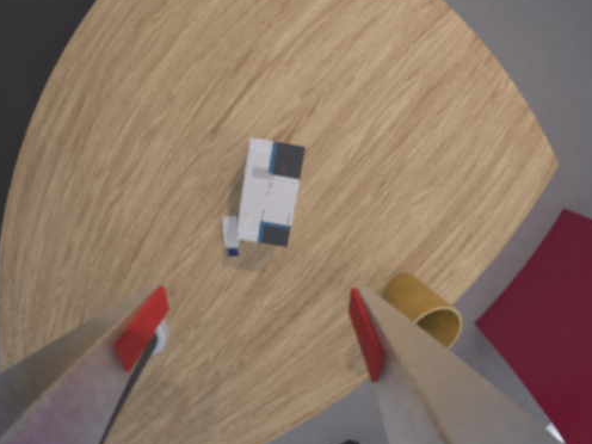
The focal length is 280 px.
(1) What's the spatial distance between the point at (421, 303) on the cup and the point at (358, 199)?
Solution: 0.133 m
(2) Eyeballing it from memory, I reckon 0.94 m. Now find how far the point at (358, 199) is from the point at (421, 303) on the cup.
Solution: 0.133 m
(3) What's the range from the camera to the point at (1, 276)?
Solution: 0.328 m
